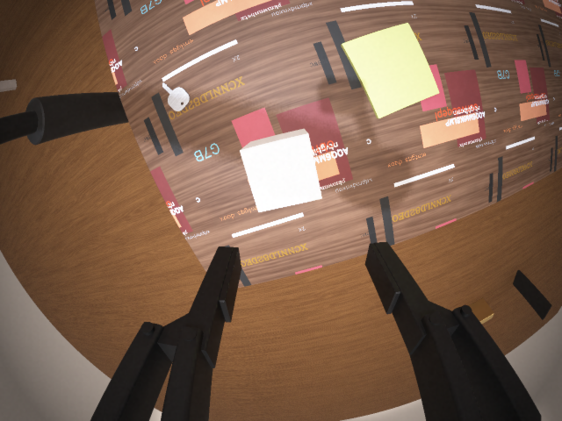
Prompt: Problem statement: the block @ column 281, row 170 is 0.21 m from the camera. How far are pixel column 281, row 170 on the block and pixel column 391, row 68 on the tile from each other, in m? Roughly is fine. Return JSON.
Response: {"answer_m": 0.18}

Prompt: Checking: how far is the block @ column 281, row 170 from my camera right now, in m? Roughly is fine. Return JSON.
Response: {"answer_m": 0.21}

